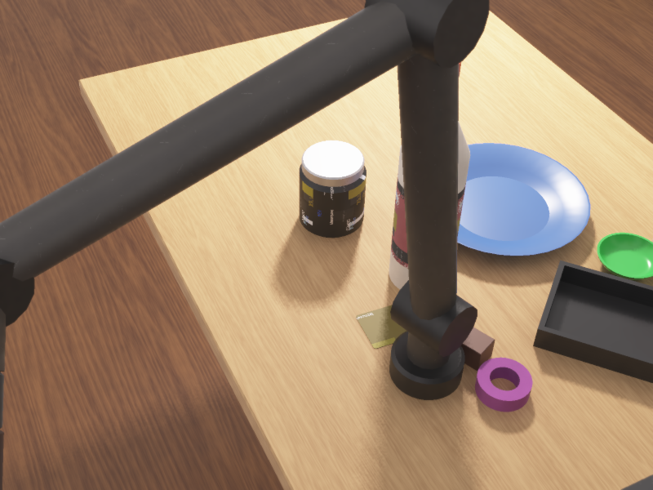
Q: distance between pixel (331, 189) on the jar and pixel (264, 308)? 0.165 m.
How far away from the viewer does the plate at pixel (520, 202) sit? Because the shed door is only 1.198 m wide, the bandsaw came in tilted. 1.21 m.
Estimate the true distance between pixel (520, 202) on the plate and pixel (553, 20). 2.15 m.
